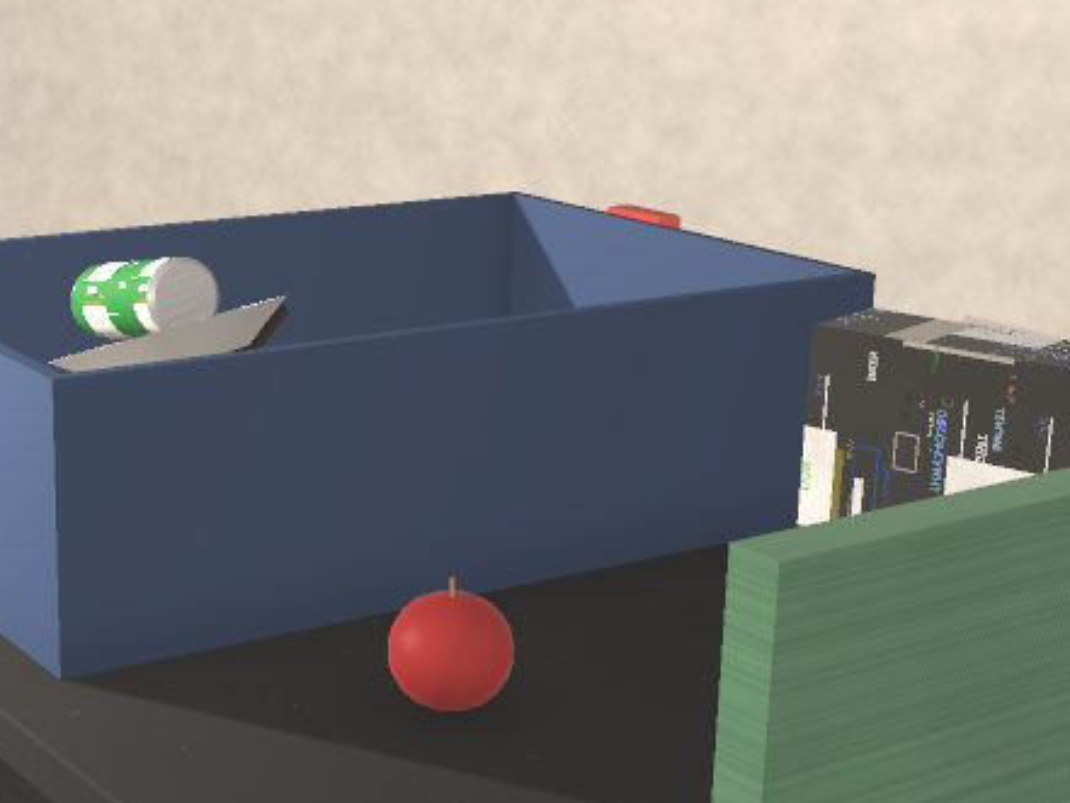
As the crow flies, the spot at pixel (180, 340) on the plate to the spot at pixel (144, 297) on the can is 7 centimeters.
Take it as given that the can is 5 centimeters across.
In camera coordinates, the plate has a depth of 135 centimeters.
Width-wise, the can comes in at 5 centimeters.
